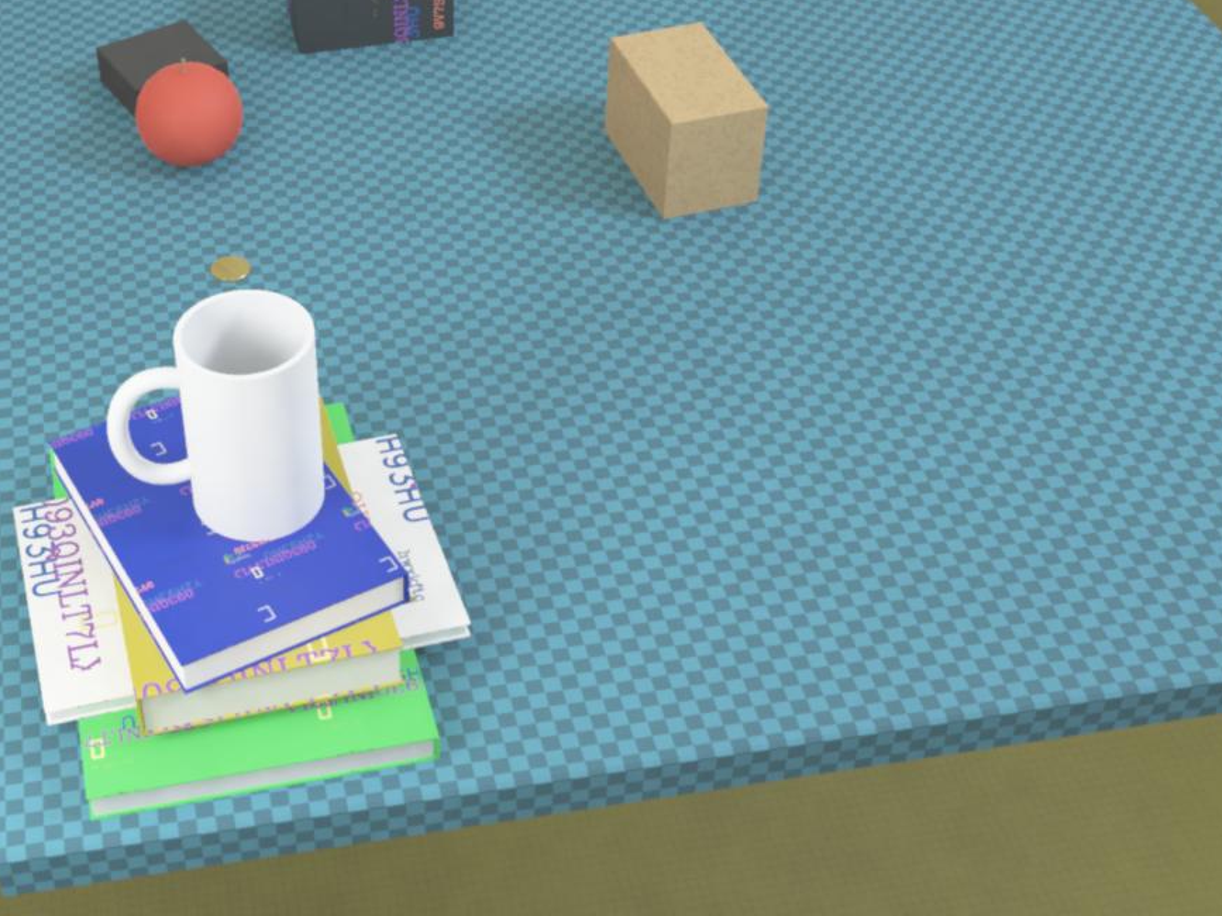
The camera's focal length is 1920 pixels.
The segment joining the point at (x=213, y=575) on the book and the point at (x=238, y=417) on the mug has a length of 3.4in.
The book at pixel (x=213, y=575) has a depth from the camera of 36.3in.
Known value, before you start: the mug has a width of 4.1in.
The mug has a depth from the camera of 36.1in.
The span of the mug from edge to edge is 4.1in.
